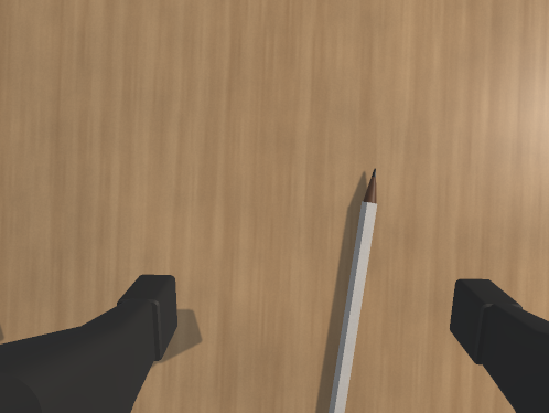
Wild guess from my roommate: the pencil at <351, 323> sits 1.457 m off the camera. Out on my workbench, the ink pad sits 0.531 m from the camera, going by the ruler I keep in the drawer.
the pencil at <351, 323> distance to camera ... 0.18 m.
